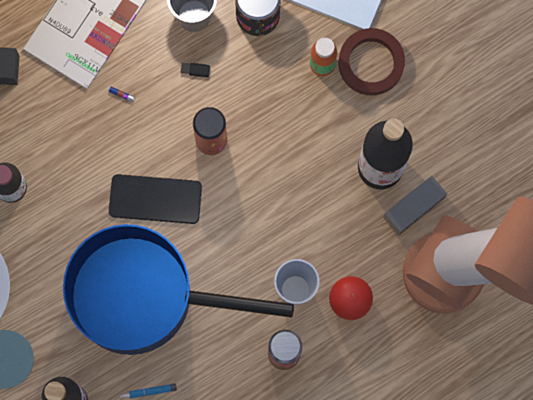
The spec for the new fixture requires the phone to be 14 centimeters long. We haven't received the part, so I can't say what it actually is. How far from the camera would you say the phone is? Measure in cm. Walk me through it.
True size ≈ 14.8 cm
Edges: (110, 195), (200, 202)
Size in the image = √((200 − 110)² + (202 − 195)²) = 90 px
Focal length ≈ 1830 px
Distance = focal length × true size / size in the image = 1830 × 14.8 / 90 = 300.9 cm
